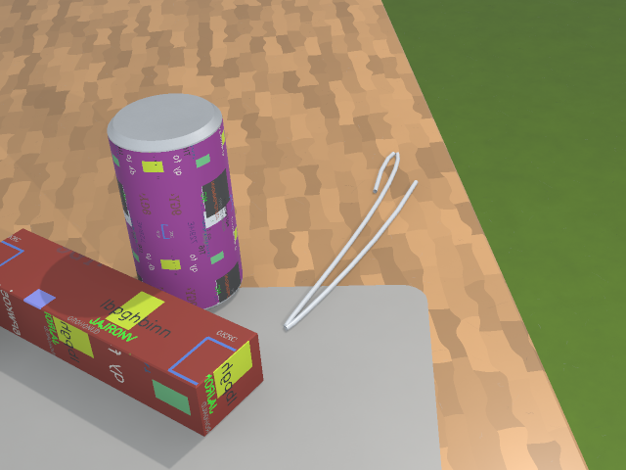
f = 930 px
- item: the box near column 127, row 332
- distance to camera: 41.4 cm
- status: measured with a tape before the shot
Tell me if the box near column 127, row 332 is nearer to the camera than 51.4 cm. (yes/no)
Yes
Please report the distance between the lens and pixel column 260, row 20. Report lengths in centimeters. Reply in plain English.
79 cm.
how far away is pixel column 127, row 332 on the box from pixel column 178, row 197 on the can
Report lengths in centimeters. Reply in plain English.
Straight line: 6.5 cm.
